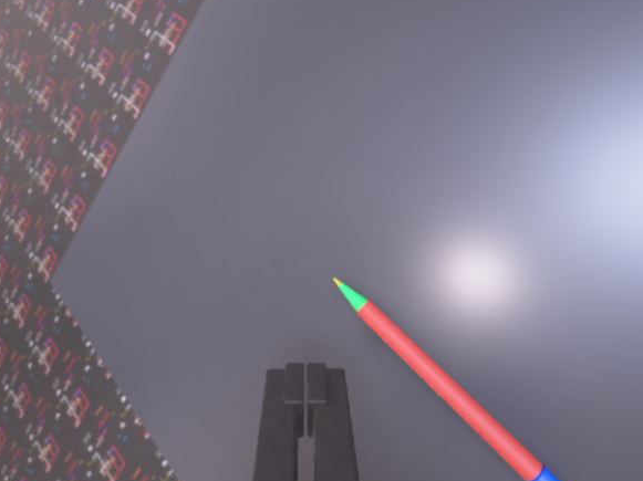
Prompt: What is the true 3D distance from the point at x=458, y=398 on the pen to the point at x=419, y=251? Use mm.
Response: About 59 mm, straight-line.

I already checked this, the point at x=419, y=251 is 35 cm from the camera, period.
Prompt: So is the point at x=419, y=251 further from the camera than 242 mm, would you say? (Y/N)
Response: Y

